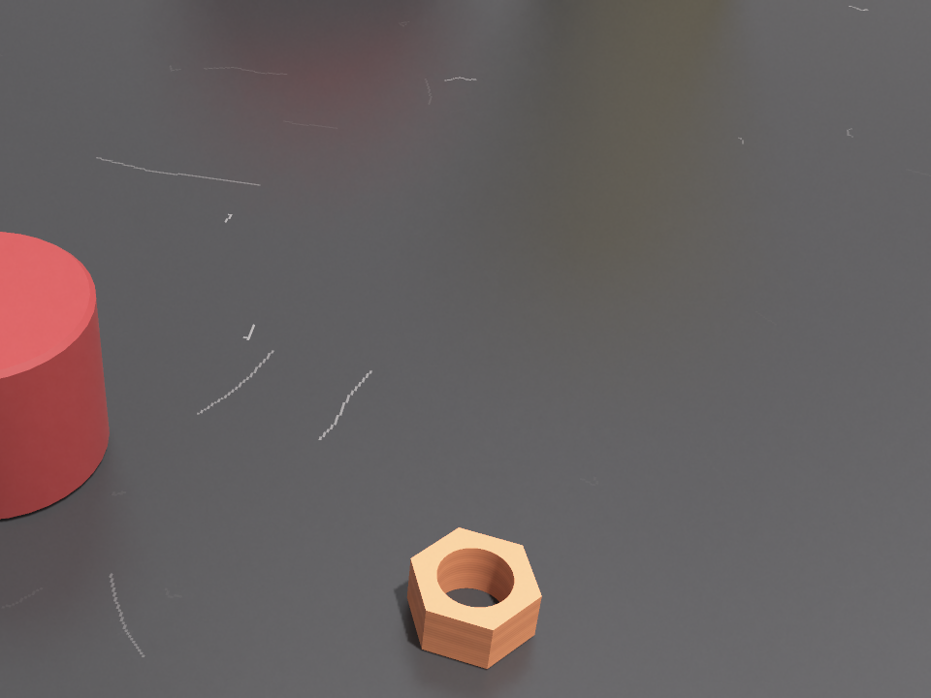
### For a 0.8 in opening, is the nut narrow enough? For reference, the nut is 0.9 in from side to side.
no

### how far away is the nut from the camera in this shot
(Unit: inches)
roughly 10.2 in

